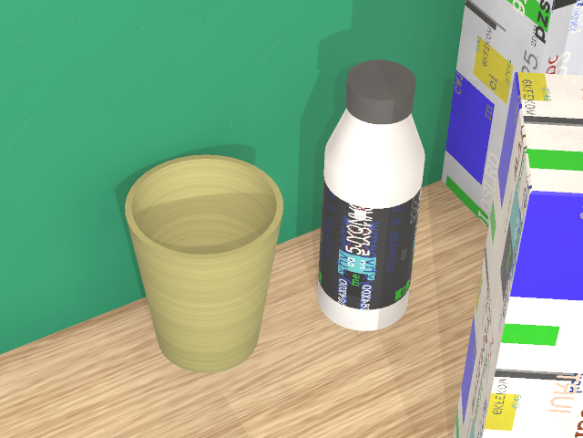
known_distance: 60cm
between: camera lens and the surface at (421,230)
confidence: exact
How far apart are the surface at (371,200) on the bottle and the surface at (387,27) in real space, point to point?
Between the surface at (371,200) on the bottle and the surface at (387,27), the distance is 8.5cm.
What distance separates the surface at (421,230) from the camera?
The surface at (421,230) has a depth from the camera of 60cm.
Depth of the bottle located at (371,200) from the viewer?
The camera sees the bottle located at (371,200) at a depth of 50.2cm.
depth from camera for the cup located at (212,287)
The cup located at (212,287) has a depth from the camera of 48.9cm.
